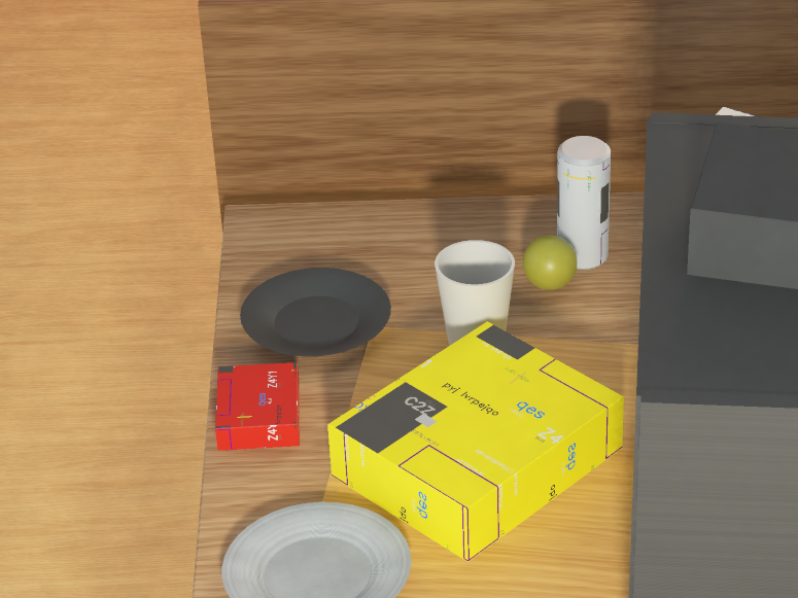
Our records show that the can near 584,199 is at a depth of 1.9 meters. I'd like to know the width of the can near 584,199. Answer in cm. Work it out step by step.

Depth: about 190.0 cm (from the question)
Opposite edges: (557, 202), (609, 202)
Span in the image = 609 - 557 = 52 px
Focal length: about 2140 px
Real span = depth * span in the image / focal length = 190.0 * 52 / 2140 = 4.6 cm
